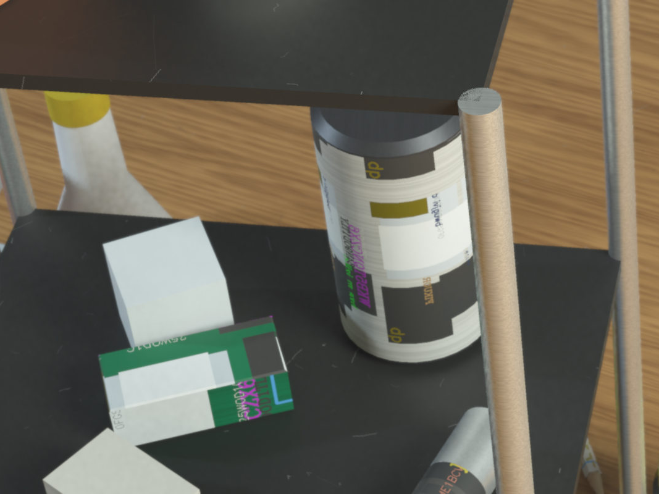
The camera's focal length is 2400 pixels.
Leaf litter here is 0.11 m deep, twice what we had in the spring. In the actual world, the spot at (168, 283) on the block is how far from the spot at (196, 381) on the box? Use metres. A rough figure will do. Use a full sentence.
The 3D distance between the spot at (168, 283) on the block and the spot at (196, 381) on the box comes to 0.05 m.
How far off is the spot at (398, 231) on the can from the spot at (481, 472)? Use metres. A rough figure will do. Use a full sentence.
As the crow flies, the spot at (398, 231) on the can to the spot at (481, 472) is 0.1 m.
